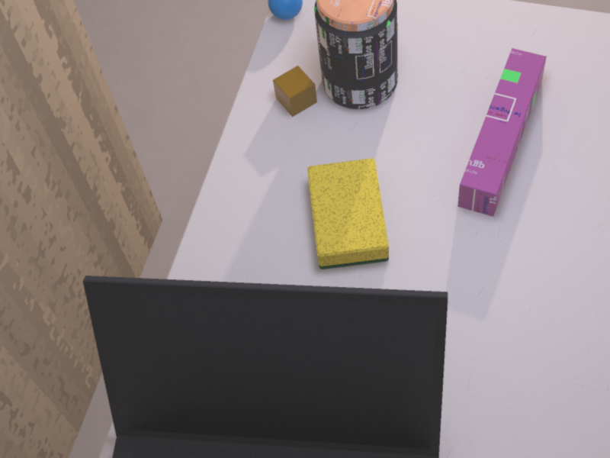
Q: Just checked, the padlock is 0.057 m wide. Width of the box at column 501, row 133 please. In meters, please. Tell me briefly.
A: Roughly 0.042 m.
